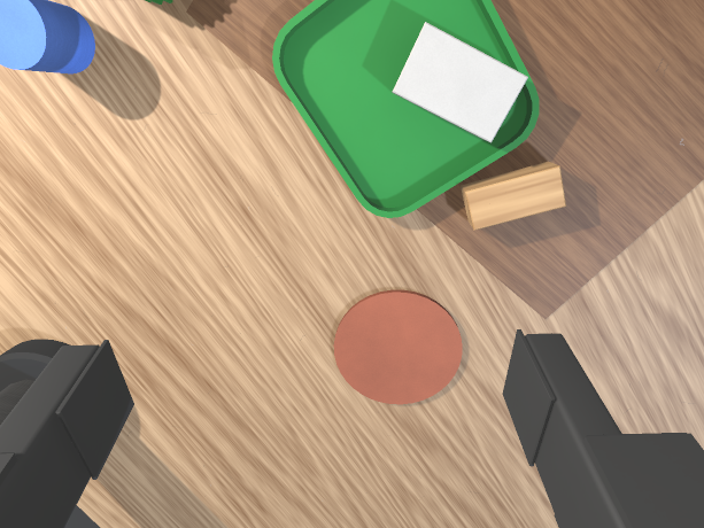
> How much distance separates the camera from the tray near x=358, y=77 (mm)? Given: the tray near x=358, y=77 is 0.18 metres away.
180 mm, going by the figure you gave.
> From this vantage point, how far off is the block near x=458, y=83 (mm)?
It's 162 mm away.
